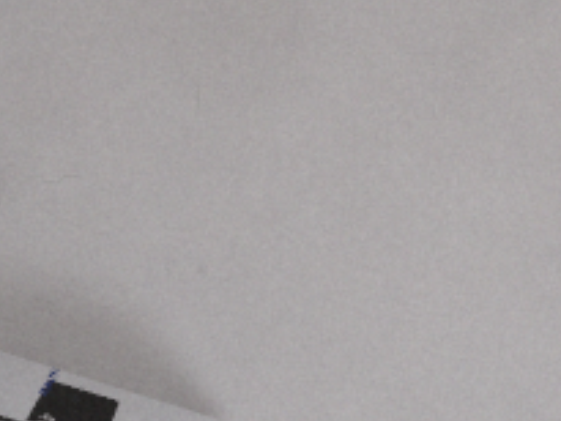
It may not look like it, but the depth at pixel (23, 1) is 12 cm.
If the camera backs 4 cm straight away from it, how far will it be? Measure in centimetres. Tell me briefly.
That would be 16 cm.
